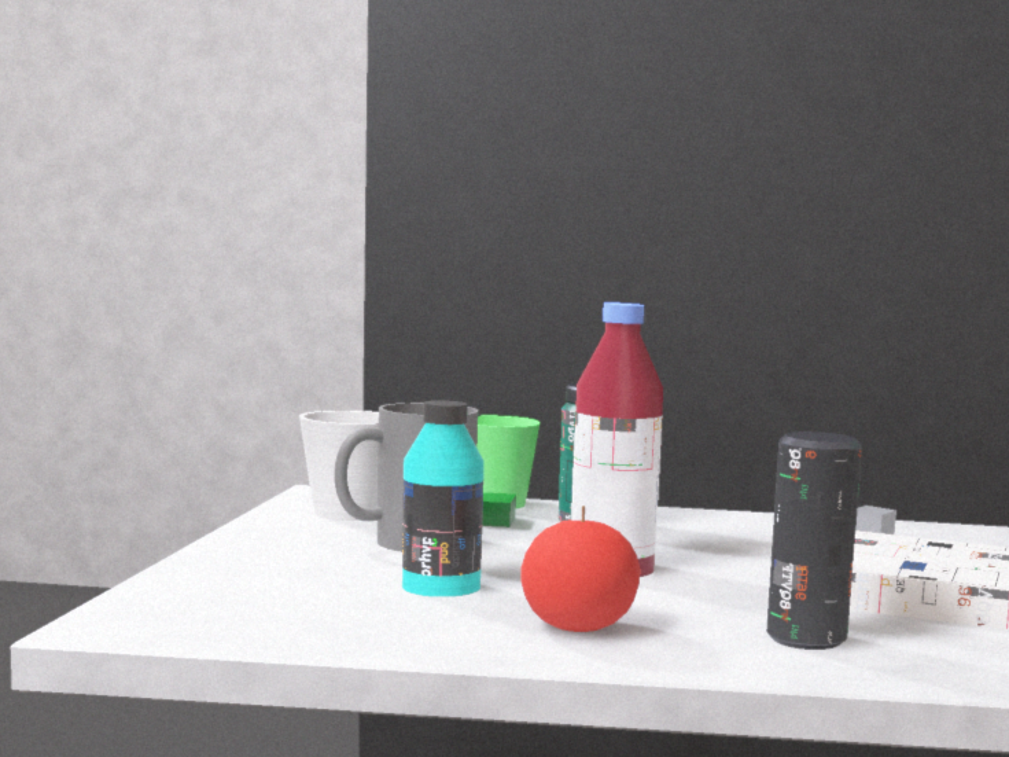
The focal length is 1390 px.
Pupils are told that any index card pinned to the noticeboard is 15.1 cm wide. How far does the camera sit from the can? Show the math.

Physical size ~ 13.8 cm
Opposite edges: (804, 649), (821, 432)
Size in the image = sqrt((821 - 804)**2 + (649 - 432)**2) = 218 px
Depth = focal length * physical size / size in the image = 1390 * 13.8 / 218 = 88.0 cm
